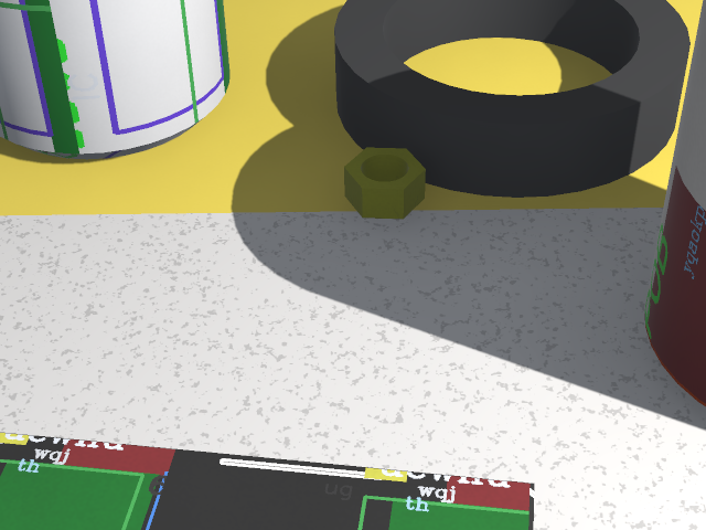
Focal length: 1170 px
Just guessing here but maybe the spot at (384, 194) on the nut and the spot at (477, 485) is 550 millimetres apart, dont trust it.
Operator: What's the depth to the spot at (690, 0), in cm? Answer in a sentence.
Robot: The range from the camera to the spot at (690, 0) is 41.2 cm.
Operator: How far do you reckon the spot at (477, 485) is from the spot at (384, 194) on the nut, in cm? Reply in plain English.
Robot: Straight-line distance, the spot at (384, 194) on the nut to the spot at (477, 485): 13.6 cm.
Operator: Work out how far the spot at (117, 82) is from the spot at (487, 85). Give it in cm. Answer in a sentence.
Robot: Going straight from the spot at (117, 82) to the spot at (487, 85) covers 11.8 cm.
